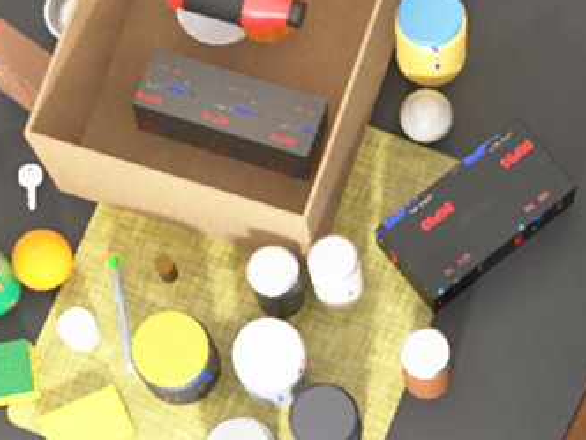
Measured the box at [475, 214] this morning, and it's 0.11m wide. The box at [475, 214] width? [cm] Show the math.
Real size = 11.0 cm (from the question)
Answer: 11.0 cm
